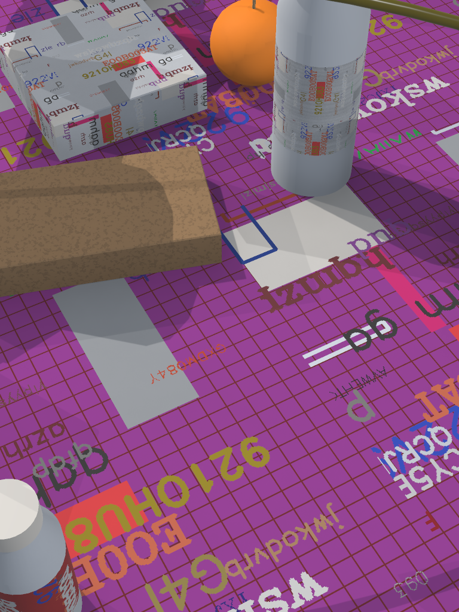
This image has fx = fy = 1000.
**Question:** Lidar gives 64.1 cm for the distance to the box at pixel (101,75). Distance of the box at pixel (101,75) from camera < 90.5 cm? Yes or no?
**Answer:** Yes

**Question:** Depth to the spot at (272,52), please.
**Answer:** The camera is separated from the spot at (272,52) by 64.4 cm.

